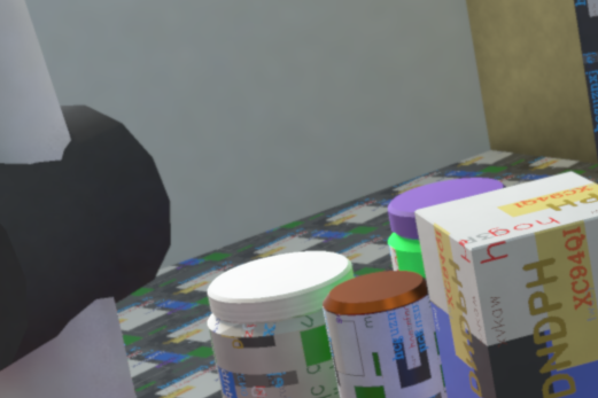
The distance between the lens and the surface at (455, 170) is 519.9 cm.
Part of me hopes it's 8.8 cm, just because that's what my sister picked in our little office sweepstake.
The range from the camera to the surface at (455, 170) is 519.9 cm.
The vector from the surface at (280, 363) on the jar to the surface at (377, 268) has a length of 341 cm.
